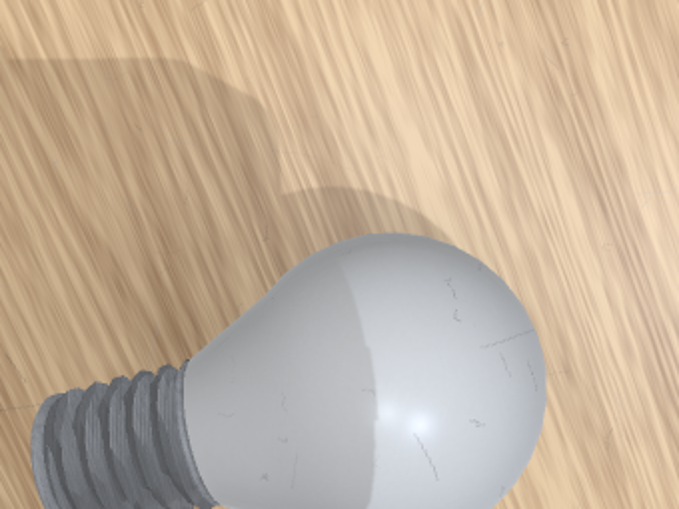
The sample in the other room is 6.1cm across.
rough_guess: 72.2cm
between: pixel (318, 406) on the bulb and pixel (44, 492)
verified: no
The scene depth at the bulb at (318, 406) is 12.9cm.
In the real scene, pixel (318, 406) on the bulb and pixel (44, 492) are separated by 4.9cm, point to point.
